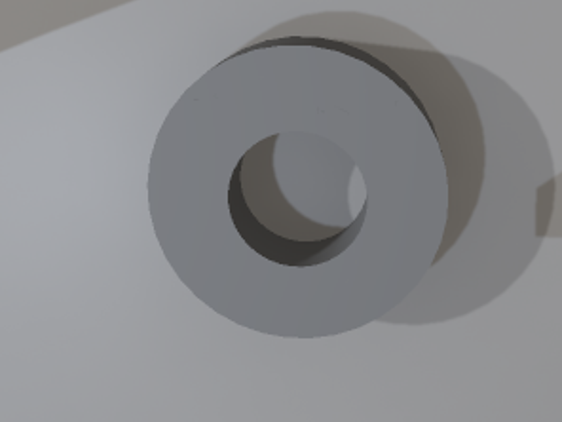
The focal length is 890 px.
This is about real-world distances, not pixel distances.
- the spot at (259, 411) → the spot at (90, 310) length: 2.1 inches.
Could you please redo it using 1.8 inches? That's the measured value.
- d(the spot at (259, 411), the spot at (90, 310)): 1.8 inches.
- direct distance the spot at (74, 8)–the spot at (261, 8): 1.5 inches.
